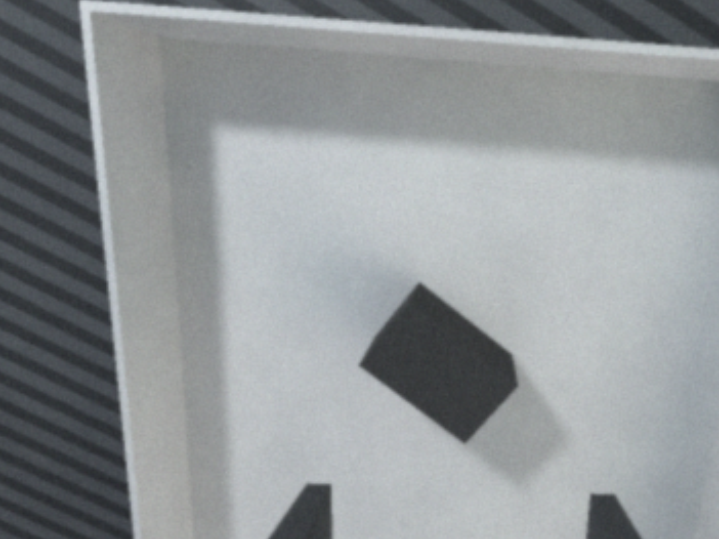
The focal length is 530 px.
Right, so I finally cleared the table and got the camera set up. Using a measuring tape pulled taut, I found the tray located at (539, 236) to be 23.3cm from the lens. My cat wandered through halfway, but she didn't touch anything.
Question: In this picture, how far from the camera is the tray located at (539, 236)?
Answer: 23.3cm.

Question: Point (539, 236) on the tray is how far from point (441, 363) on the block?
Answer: 7.4cm.

